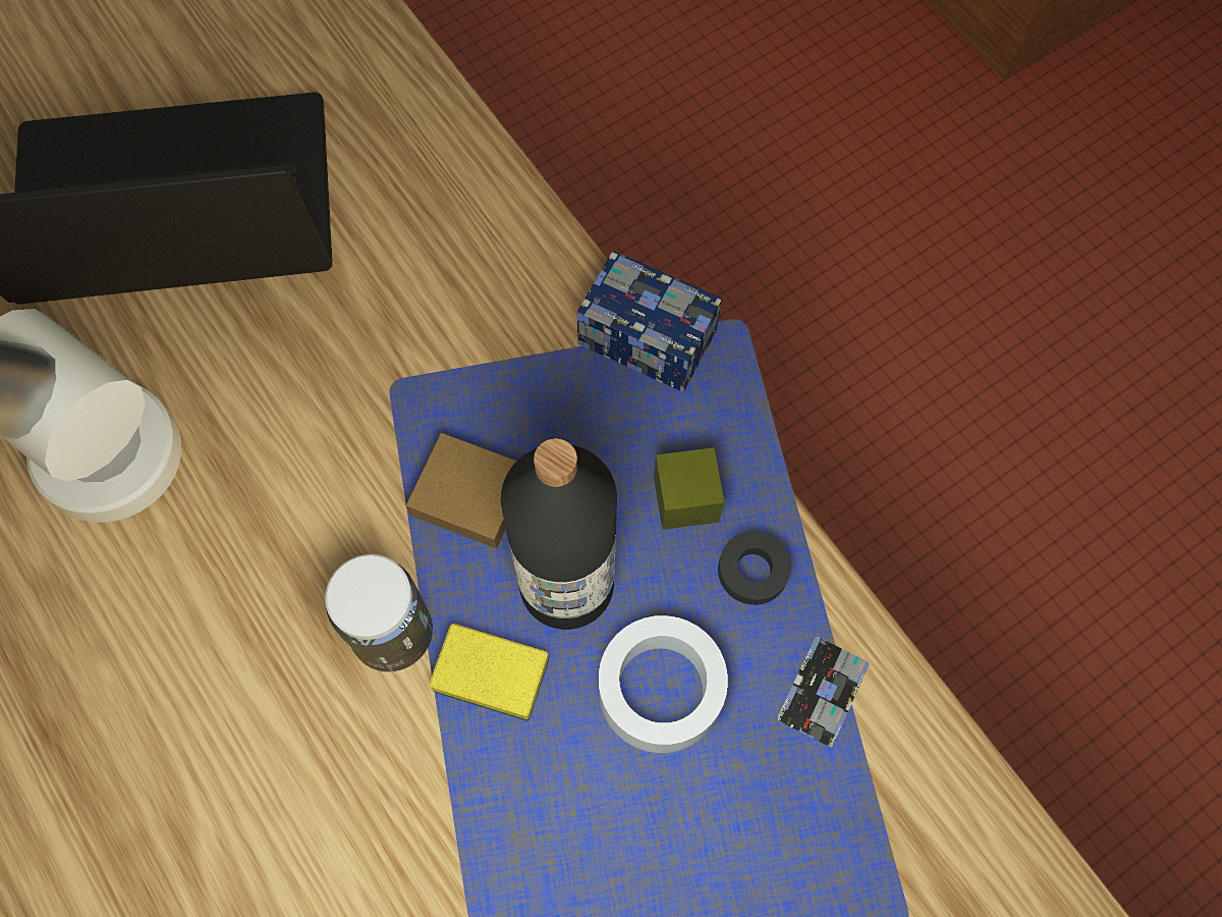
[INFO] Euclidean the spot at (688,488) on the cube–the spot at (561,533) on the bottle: 10 inches.
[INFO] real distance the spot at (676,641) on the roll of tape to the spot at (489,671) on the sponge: 7 inches.
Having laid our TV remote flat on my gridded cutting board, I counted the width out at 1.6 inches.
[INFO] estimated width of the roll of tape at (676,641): 4 inches.
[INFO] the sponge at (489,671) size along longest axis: 4 inches.
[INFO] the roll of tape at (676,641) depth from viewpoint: 43 inches.
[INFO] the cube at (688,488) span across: 2 inches.
